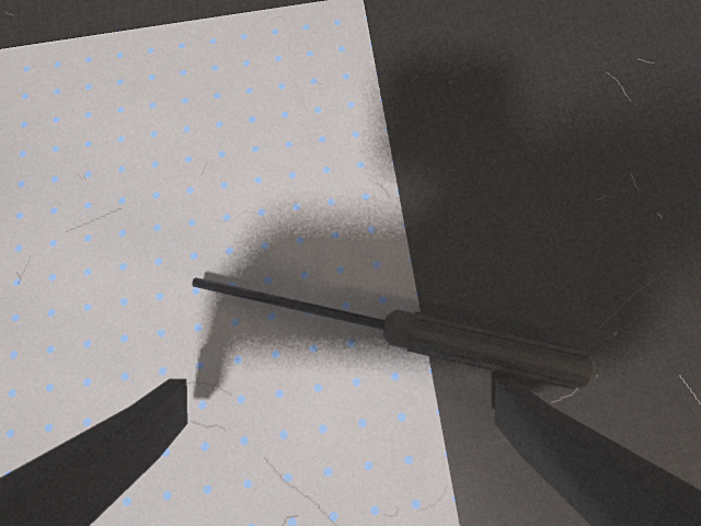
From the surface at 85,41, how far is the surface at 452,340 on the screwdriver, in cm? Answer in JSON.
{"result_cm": 21.6}
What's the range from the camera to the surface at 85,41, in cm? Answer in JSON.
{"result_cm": 20.9}
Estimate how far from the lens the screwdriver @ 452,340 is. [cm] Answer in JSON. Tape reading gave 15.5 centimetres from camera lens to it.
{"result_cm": 15.5}
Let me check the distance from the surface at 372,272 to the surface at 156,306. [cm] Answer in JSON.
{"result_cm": 8.8}
